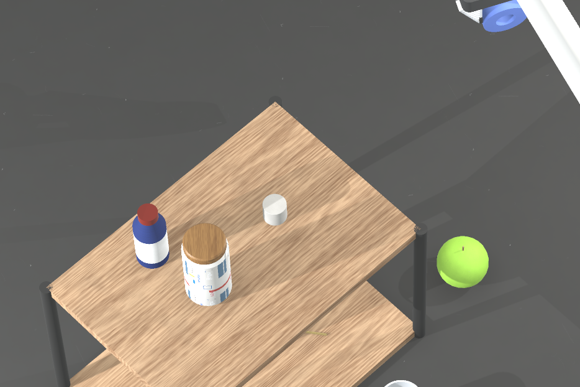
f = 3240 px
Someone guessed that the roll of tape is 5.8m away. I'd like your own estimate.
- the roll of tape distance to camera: 4.95m
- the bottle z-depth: 4.68m
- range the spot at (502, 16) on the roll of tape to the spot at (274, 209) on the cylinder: 0.48m
